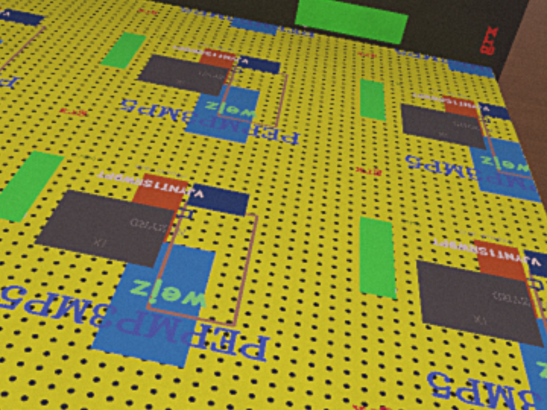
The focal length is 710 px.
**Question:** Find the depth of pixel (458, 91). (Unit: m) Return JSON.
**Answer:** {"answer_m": 0.676}

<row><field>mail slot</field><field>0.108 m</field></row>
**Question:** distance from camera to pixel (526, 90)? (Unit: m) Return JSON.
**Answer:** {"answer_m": 2.619}

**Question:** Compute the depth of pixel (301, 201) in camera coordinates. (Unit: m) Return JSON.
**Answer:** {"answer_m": 0.481}

